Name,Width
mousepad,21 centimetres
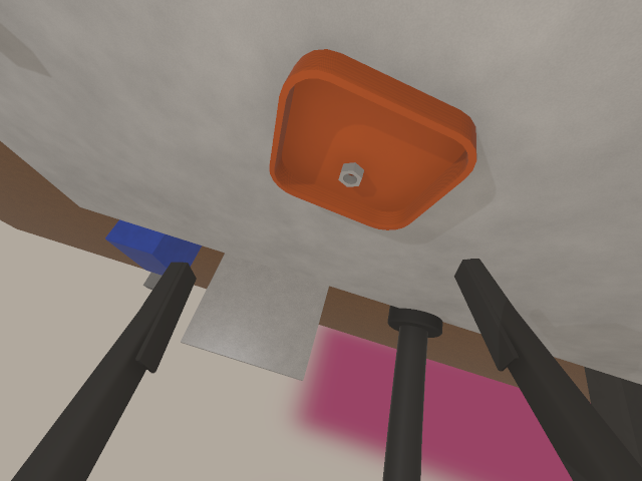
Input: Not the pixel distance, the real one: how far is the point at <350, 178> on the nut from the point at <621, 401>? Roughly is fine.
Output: 201 centimetres
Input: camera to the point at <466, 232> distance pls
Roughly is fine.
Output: 23 centimetres
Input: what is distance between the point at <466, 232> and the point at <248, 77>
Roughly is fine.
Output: 21 centimetres
